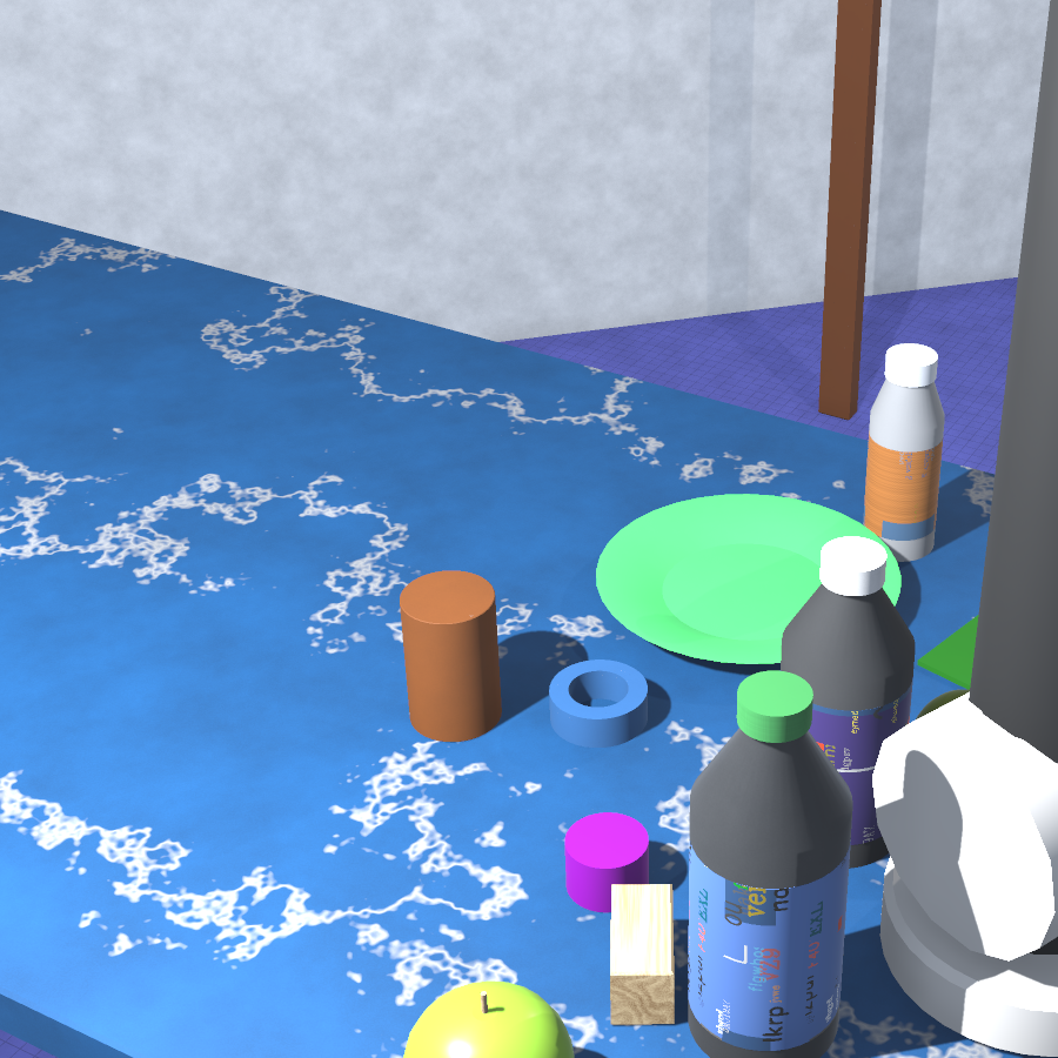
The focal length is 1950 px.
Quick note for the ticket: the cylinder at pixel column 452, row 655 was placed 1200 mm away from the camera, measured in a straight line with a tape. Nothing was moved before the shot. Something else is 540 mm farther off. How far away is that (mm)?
1740 mm.
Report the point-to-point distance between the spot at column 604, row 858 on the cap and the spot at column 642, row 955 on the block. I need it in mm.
84 mm.
